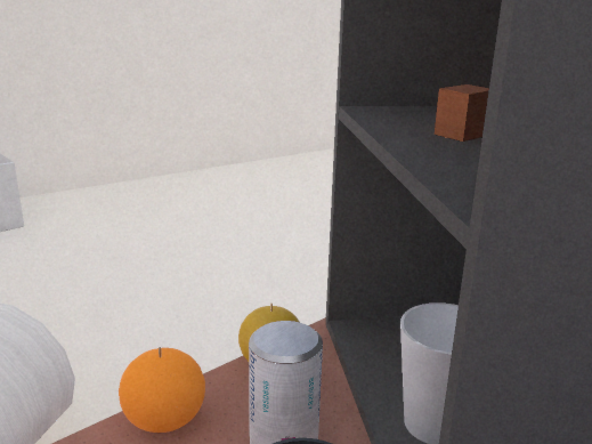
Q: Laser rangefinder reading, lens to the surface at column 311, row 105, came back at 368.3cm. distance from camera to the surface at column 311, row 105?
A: 368.3cm
